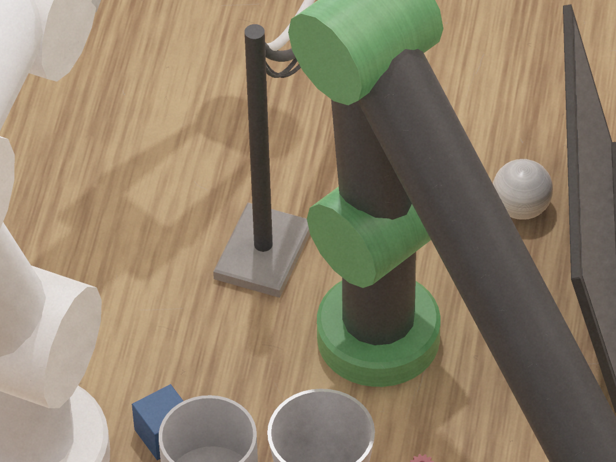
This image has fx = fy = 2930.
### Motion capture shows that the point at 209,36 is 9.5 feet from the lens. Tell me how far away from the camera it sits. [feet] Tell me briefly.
9.5 feet, as you mentioned.

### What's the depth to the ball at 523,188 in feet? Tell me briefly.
Depth: 8.9 feet.

